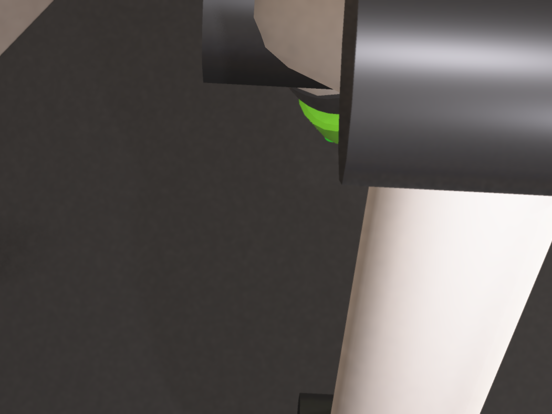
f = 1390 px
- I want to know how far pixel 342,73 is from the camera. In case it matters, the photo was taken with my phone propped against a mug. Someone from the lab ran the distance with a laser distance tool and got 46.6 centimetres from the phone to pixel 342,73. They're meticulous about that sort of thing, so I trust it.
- 46.6 centimetres
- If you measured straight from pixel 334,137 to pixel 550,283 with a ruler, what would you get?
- 31.6 centimetres
